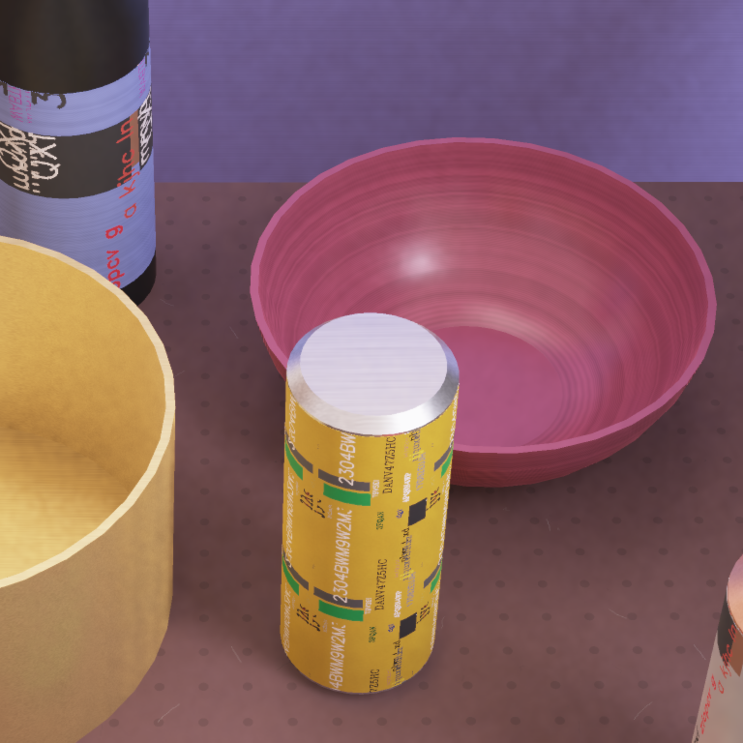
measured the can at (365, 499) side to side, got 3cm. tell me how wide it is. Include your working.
Real span ≈ 3.0 cm, as given
No estimate is needed, so the answer is 3.0 cm.
